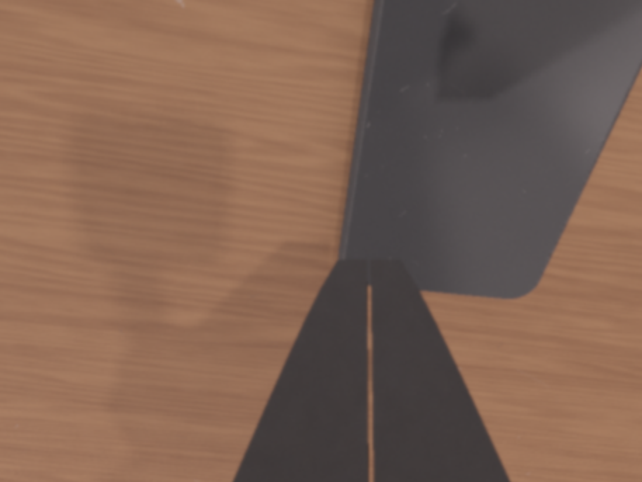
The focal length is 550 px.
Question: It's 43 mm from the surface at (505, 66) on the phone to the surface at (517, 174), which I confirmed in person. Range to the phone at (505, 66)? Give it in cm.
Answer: It's 16.9 cm away.

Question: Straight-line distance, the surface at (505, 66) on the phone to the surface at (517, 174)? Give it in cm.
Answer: Using the given value, 4.3 cm.

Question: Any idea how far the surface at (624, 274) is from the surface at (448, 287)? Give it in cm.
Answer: I get 8.1 cm.

